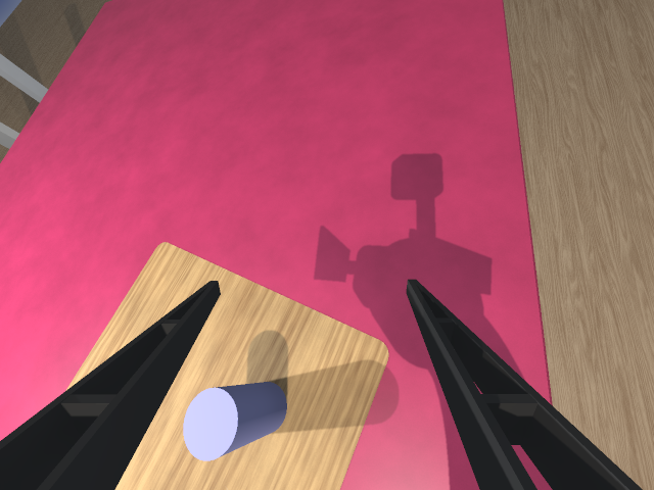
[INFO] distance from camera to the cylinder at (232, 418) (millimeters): 173
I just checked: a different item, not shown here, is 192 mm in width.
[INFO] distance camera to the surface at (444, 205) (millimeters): 264
